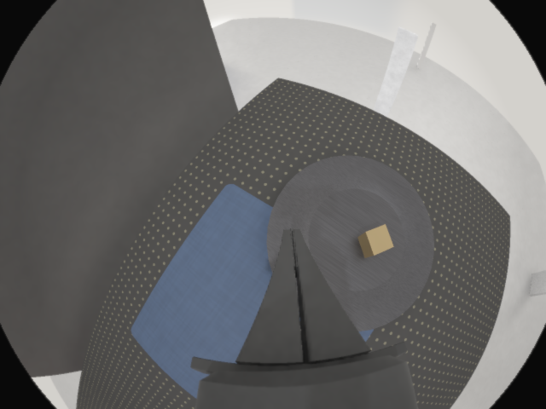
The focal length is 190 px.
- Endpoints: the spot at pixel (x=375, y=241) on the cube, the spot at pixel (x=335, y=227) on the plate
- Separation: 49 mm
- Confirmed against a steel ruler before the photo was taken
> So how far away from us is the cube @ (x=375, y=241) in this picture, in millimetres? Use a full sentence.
Seen from the camera, the cube @ (x=375, y=241) lies at a depth of 162 mm.
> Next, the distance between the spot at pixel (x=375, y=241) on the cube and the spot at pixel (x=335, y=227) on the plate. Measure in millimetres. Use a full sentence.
Taking depth into account, the spot at pixel (x=375, y=241) on the cube and the spot at pixel (x=335, y=227) on the plate are 49 mm apart.
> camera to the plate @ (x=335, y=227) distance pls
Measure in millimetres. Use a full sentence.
Along the camera's viewing axis, the plate @ (x=335, y=227) is 197 mm out.
